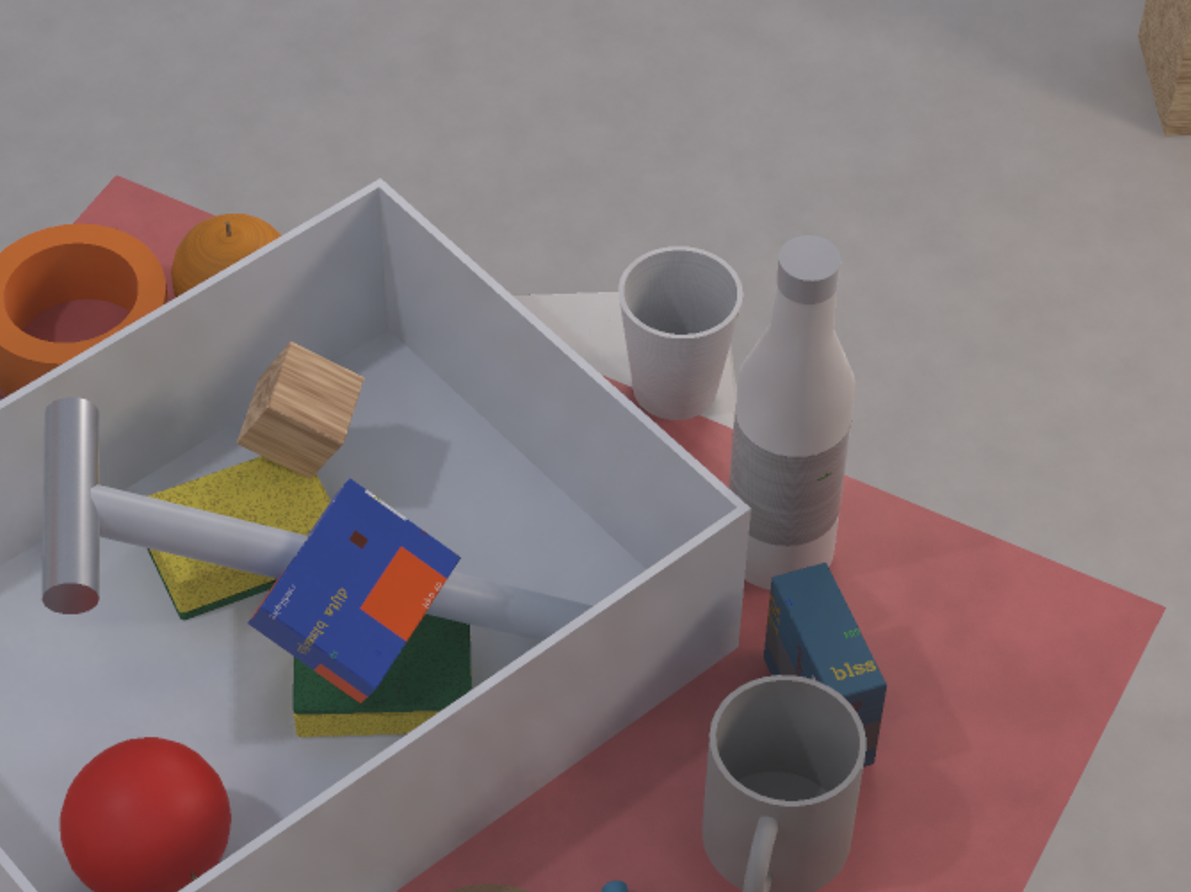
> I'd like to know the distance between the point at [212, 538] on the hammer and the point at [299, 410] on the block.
about 0.4 ft
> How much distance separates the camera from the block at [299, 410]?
about 5 ft
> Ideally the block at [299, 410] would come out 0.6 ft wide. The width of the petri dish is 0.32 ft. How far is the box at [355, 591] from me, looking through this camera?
about 4.7 ft
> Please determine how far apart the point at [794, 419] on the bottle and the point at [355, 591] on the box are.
about 0.8 ft
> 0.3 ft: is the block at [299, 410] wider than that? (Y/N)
N
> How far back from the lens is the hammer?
about 4.6 ft
